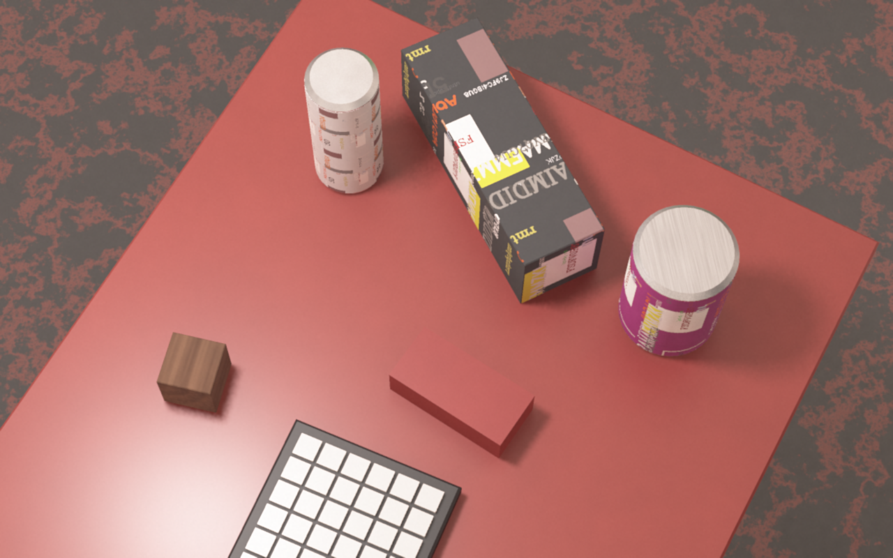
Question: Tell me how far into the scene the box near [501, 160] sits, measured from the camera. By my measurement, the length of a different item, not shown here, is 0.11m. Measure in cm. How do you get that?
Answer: Real size ≈ 21.3 cm
Opposite edges: (432, 36), (570, 280)
Apparent size = √((570 − 432)² + (280 − 36)²) = 280 px
Focal length ≈ 1700 px
Depth = focal length × real size / apparent size = 1700 × 21.3 / 280 = 129.3 cm
